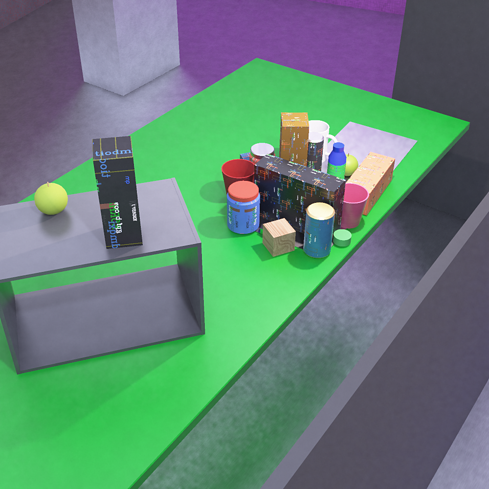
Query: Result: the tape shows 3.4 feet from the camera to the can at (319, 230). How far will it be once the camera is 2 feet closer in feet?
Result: 1.4 feet
